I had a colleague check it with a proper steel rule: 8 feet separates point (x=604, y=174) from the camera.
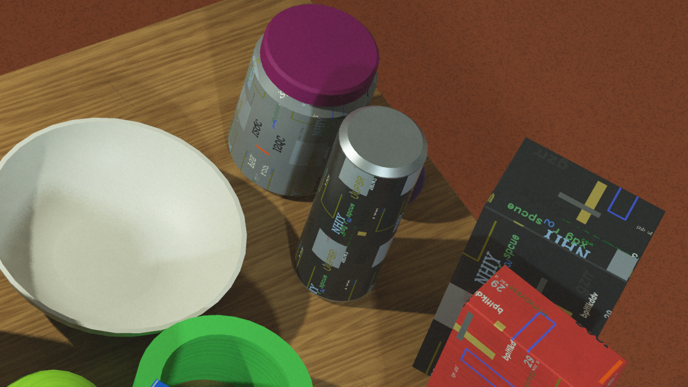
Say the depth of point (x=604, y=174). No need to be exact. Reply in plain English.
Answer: The camera is separated from point (x=604, y=174) by 8 feet.
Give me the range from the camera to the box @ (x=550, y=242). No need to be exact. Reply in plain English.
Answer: The distance from the camera to the box @ (x=550, y=242) is 4 feet.
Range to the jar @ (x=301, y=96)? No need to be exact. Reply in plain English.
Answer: The jar @ (x=301, y=96) is at a depth of 5 feet.
